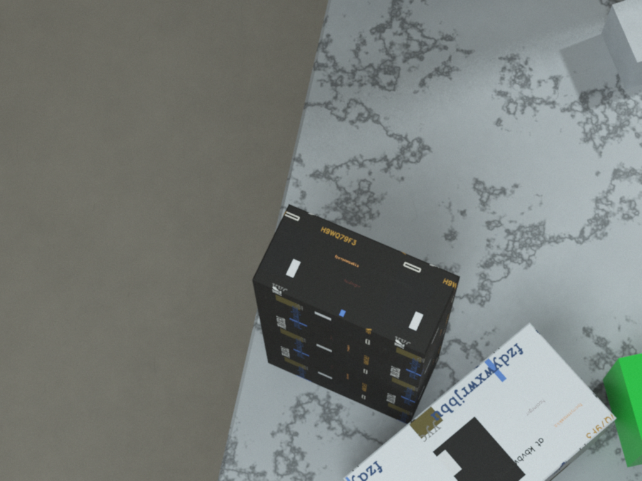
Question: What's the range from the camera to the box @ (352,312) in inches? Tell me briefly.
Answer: That's 27.1 inches.

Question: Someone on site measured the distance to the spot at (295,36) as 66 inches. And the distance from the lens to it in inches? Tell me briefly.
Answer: It's 66 inches.

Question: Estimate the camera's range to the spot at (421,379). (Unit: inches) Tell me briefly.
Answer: 29.6 inches from the camera.

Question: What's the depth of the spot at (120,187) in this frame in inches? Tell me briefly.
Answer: The depth is 63.9 inches.

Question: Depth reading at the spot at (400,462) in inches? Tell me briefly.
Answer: The camera is 30.1 inches from the spot at (400,462).

